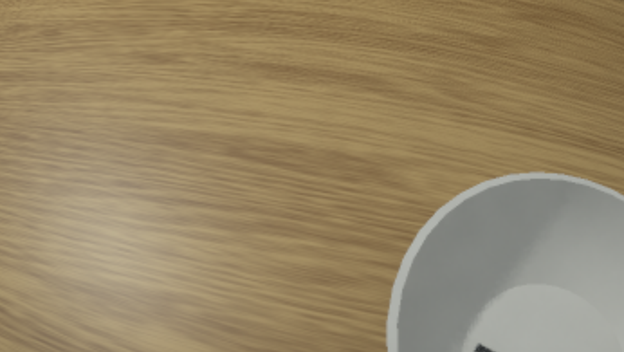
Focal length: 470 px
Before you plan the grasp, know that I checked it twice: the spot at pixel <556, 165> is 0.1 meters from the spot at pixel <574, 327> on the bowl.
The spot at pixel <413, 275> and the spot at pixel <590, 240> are 0.09 meters apart.
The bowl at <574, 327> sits 0.18 meters from the camera.
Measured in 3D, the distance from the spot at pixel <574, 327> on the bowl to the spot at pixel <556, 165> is 0.1 meters.
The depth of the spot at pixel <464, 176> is 0.24 meters.
